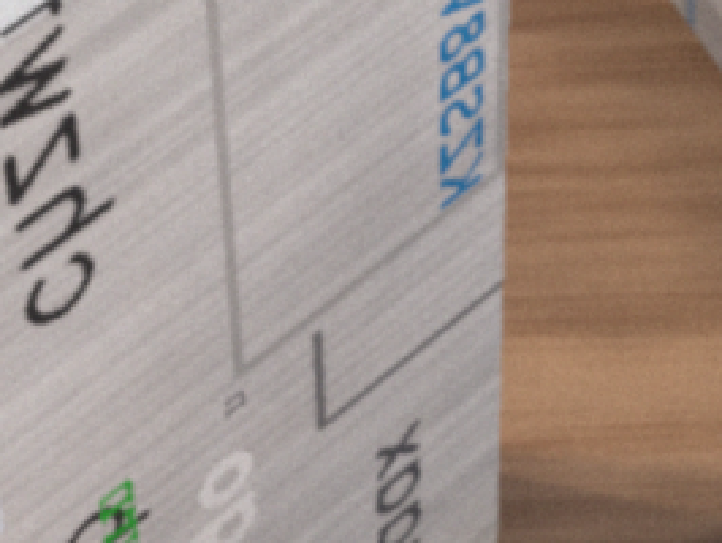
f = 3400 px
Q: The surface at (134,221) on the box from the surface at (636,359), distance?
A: 17.2cm
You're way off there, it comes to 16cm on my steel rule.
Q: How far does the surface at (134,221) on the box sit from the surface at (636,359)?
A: 16cm
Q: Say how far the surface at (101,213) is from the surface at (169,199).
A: 1.1cm
